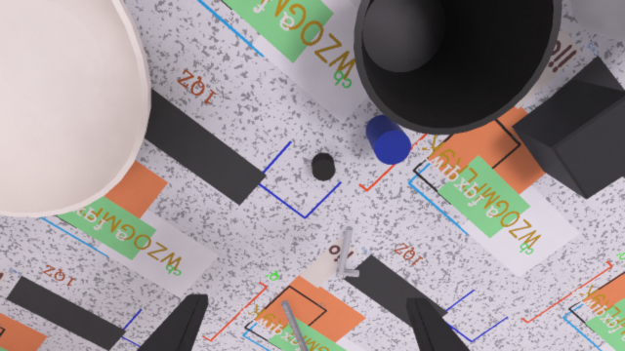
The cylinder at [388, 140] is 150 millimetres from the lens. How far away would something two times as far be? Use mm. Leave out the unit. 300
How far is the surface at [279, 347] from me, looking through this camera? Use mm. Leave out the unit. 236
